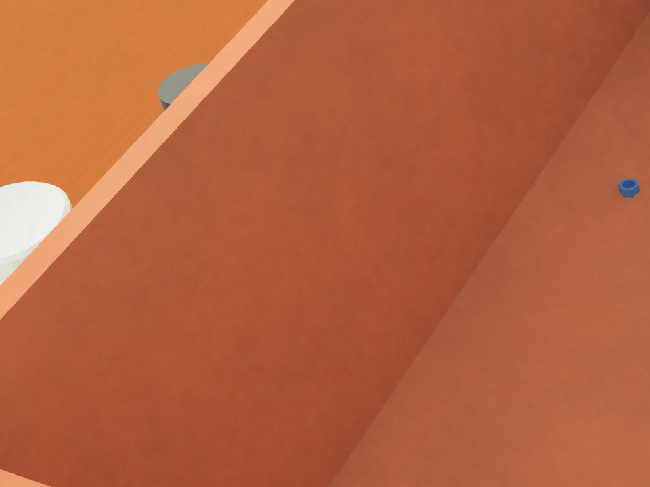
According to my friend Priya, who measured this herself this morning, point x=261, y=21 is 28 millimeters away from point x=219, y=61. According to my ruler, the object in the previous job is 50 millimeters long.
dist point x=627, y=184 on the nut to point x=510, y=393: 154 millimeters
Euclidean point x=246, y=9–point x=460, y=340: 720 millimeters
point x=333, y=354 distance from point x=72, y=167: 631 millimeters
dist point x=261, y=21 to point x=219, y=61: 28 millimeters
